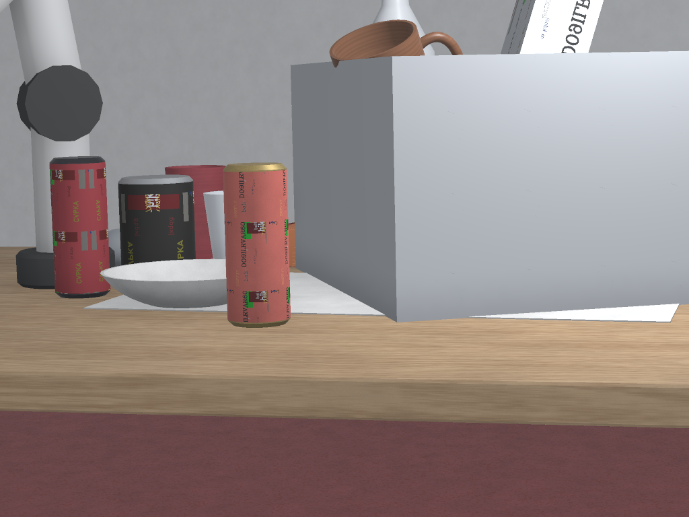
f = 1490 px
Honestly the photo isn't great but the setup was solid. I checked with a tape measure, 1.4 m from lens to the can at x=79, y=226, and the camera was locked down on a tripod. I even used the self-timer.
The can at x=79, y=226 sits 1.4 m from the camera.
